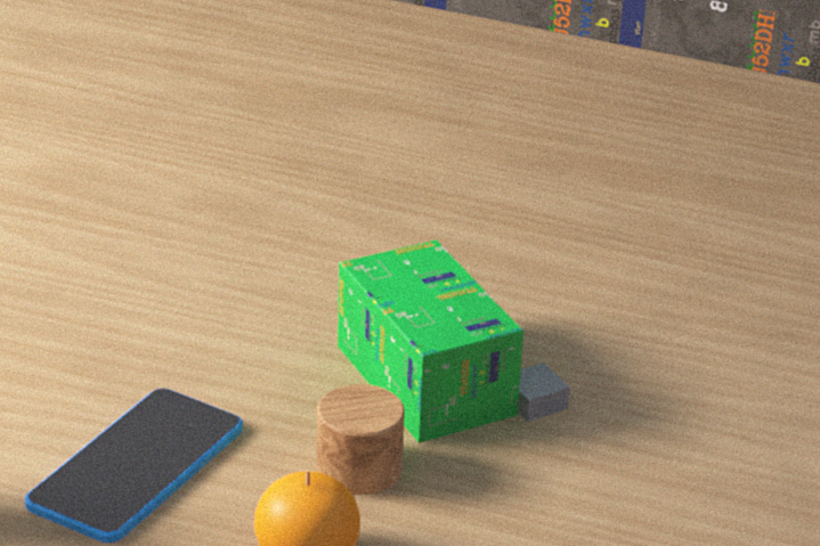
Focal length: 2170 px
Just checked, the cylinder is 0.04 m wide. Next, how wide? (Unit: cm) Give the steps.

True size ≈ 4.0 cm (given)
Answer: 4.0 cm
